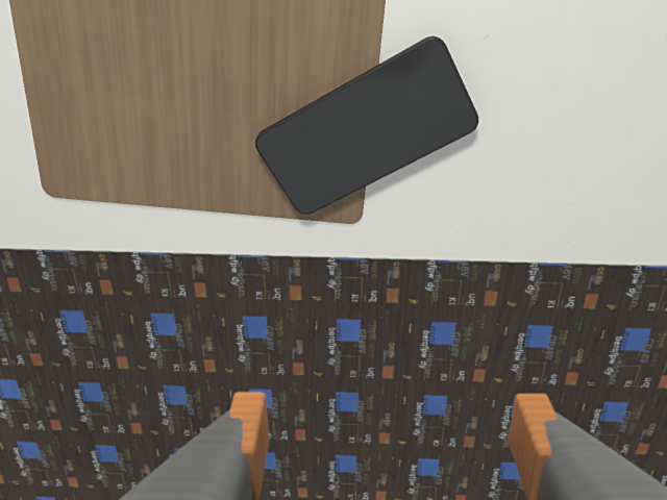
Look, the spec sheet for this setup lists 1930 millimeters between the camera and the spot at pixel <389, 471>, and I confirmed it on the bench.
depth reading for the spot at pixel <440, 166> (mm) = 545
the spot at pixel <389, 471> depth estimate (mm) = 1930
